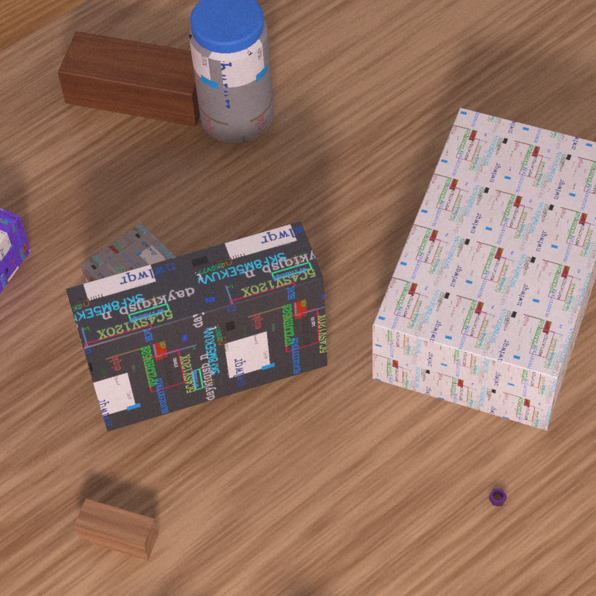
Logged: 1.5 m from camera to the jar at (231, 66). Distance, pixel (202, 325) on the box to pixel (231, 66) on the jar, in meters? 0.3 m
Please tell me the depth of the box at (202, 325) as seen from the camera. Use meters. 1.3 m
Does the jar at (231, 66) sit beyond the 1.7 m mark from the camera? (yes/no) no
